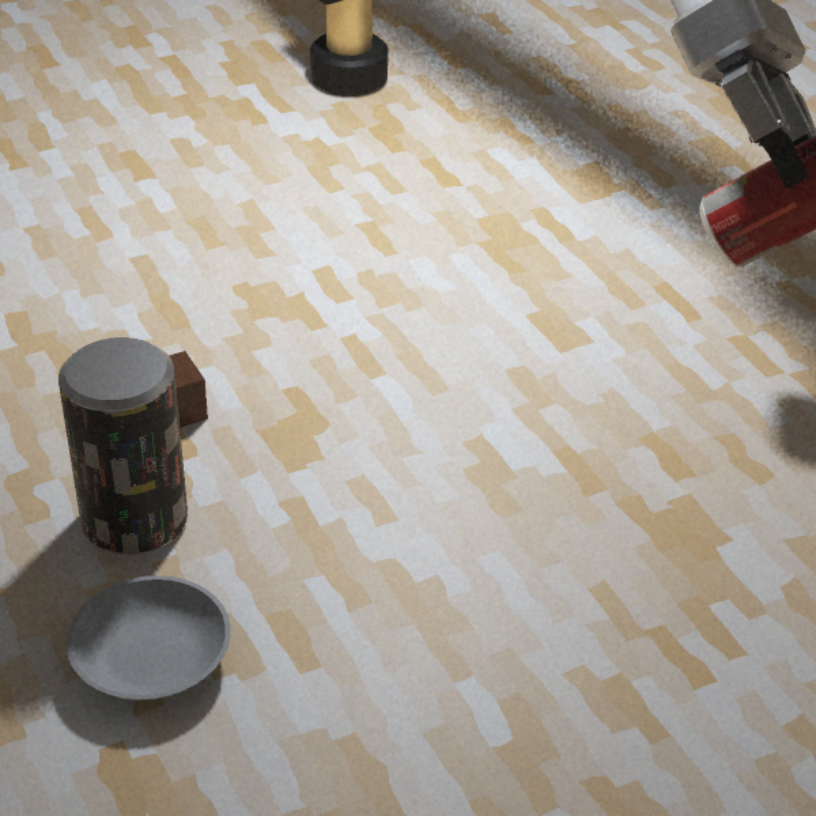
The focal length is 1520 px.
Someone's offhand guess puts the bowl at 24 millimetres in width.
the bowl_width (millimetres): 91
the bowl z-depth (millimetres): 873
